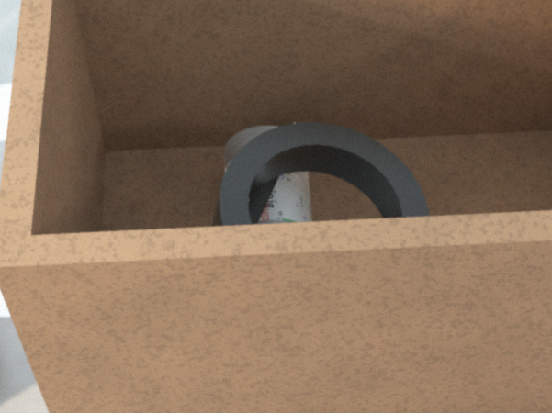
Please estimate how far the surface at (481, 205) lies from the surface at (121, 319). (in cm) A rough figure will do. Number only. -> 26
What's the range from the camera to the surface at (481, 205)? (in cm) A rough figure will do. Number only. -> 63
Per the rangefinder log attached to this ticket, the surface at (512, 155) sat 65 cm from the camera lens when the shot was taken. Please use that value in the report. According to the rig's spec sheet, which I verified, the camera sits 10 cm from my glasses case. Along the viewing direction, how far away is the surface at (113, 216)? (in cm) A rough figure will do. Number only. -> 63
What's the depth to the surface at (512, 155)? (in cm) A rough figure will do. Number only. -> 65
